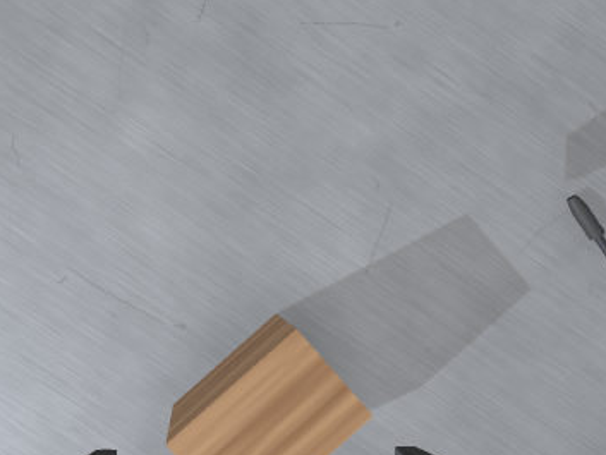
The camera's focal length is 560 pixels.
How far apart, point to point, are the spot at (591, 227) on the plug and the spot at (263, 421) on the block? 7.4 inches.
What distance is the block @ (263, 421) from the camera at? 8.2 inches.
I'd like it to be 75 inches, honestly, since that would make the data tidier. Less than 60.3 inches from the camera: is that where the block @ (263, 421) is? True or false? True.
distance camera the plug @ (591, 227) 11.6 inches.
